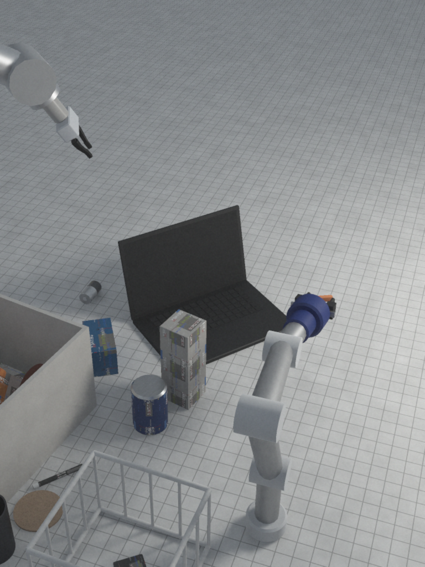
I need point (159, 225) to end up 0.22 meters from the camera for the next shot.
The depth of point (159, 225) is 2.28 meters.
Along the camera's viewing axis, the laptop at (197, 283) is 1.97 meters out.
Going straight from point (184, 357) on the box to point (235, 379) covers 0.21 meters.
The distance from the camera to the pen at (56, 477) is 1.51 meters.
